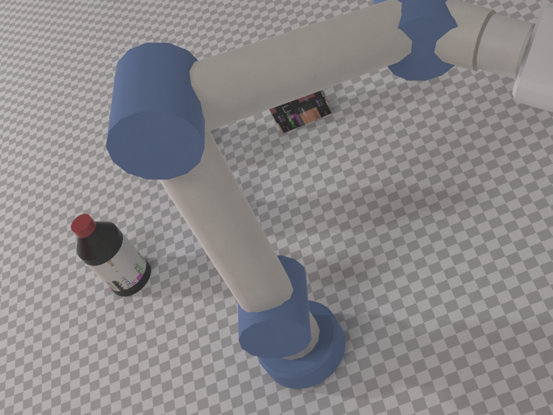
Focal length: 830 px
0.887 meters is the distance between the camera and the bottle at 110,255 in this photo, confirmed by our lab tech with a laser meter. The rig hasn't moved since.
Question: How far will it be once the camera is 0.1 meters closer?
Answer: 0.787 meters.

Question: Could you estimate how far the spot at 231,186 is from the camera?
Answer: About 0.612 meters.

